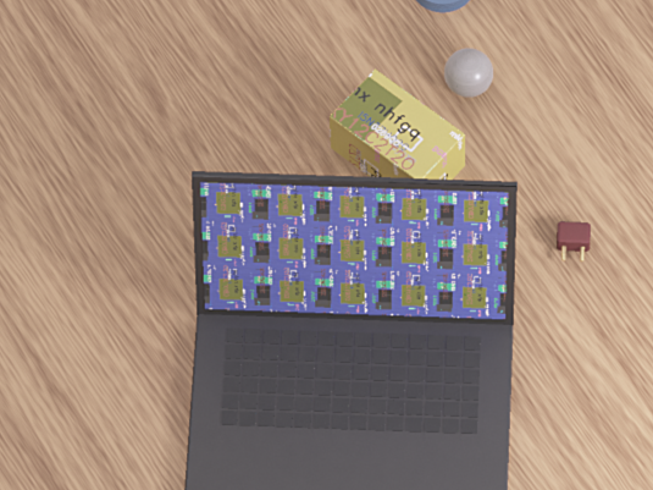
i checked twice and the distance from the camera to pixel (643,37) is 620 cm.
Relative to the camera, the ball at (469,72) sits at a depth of 611 cm.
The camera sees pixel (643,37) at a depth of 620 cm.
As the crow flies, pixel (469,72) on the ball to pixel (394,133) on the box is 14 cm.
